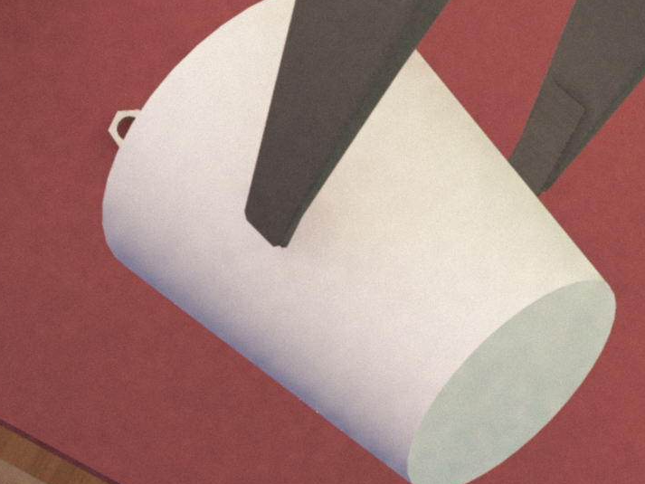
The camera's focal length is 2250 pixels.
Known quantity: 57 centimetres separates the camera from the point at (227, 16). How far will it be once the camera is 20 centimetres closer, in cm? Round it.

37

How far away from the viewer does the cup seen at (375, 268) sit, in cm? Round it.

36

